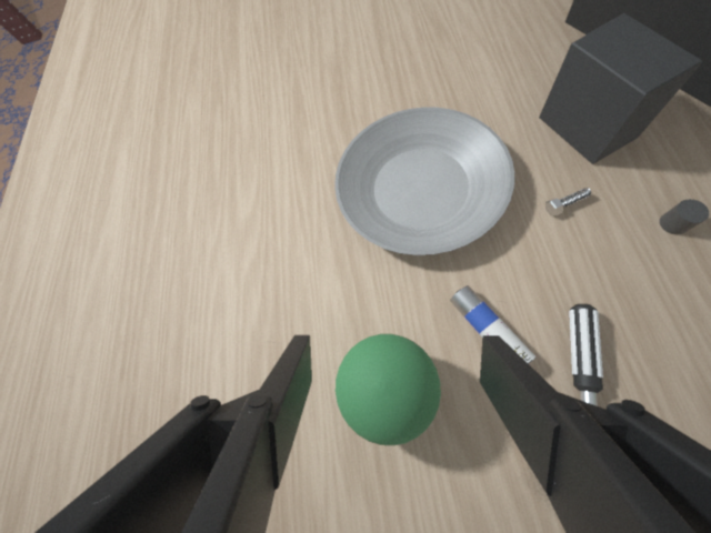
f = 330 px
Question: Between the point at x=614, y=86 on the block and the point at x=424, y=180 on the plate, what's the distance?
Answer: 14.4 centimetres

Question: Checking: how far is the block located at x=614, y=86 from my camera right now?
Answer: 23 centimetres

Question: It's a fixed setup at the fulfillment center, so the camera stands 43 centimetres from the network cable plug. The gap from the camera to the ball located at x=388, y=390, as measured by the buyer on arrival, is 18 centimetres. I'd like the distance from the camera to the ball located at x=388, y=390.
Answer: 18 centimetres

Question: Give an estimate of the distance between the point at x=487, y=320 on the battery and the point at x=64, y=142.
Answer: 51.1 centimetres

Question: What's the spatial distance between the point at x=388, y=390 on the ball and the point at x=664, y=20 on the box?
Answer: 36.7 centimetres

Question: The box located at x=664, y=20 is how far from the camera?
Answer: 27.2 centimetres

